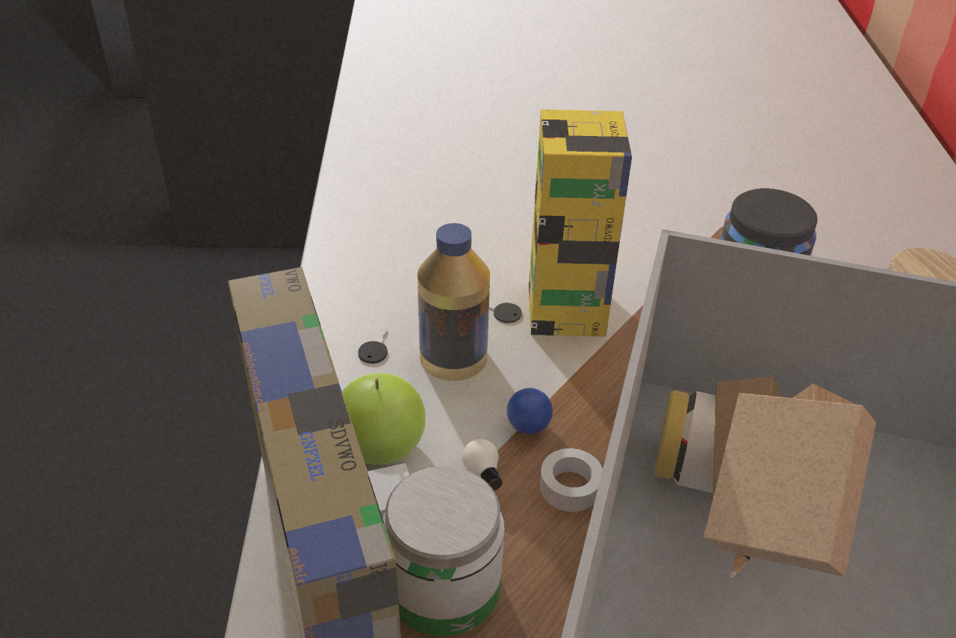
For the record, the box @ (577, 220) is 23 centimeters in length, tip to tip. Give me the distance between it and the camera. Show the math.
True span = 23.0 cm, as given
Edge pixels: (572, 335), (587, 110)
Apparent span = √((587 − 572)² + (335 − 110)²) = 225 px
Focal length ≈ 960 px
Depth = focal length × true span ÷ apparent span = 960 × 23.0 ÷ 225 = 98.1 cm
